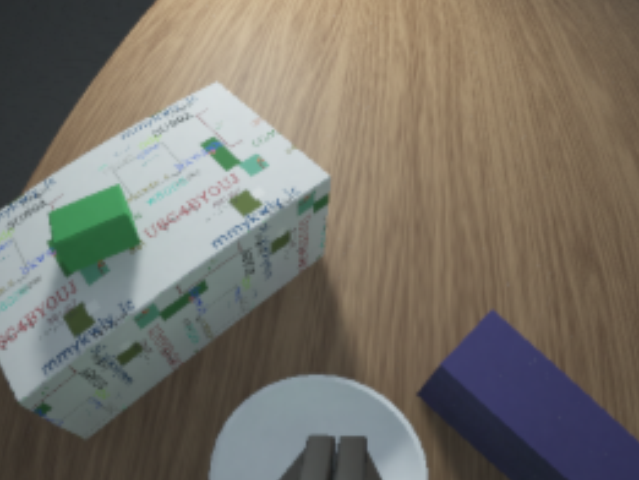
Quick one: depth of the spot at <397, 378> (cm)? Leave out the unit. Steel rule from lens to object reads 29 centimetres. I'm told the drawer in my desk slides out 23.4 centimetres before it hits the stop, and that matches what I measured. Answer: 29
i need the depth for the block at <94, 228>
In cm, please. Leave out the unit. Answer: 21.2
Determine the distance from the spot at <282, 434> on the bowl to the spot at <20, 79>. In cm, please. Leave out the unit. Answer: 215.2
